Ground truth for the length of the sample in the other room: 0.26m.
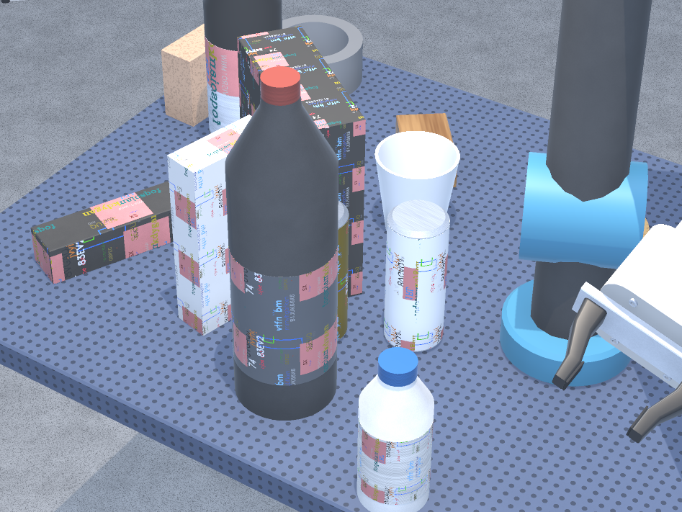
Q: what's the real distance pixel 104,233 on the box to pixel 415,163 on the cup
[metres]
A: 0.31 m
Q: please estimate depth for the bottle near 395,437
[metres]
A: 1.2 m
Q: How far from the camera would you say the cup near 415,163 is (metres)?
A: 1.55 m
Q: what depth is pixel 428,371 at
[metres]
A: 1.39 m
